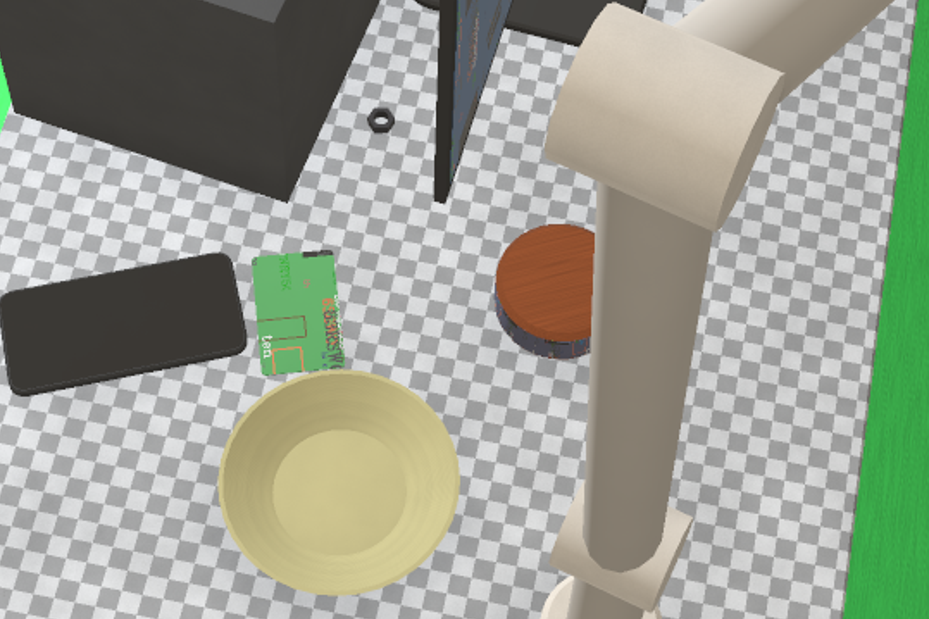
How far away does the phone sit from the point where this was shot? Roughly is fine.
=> 1.5 meters
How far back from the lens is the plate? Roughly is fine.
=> 1.5 meters
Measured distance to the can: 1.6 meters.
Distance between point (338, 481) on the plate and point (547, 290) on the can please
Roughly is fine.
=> 0.2 meters
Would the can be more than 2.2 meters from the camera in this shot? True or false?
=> False
